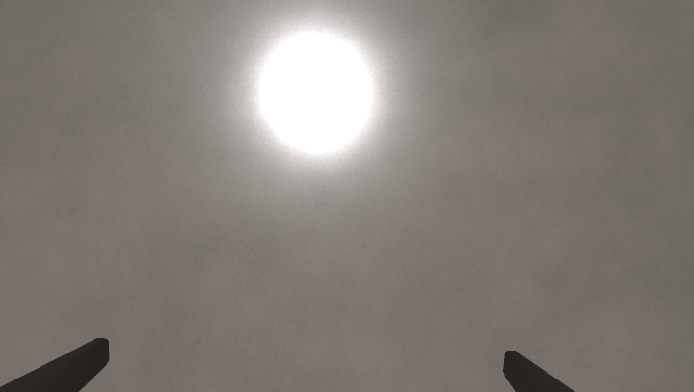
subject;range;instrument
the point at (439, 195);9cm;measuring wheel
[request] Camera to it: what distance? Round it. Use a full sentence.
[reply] The point at (439, 195) sits 9cm from the camera.
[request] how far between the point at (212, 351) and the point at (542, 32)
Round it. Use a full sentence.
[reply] Going straight from the point at (212, 351) to the point at (542, 32) covers 11cm.
